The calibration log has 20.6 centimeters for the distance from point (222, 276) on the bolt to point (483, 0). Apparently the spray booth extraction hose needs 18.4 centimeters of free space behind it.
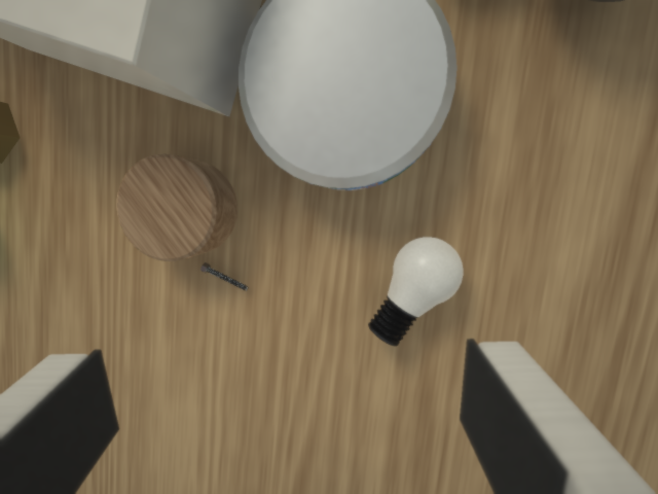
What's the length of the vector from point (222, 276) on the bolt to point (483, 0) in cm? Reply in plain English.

The direct distance between point (222, 276) on the bolt and point (483, 0) works out to 20.6 centimeters.

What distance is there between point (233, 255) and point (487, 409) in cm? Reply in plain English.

Measured point to point, point (233, 255) and point (487, 409) are 17.5 centimeters apart.

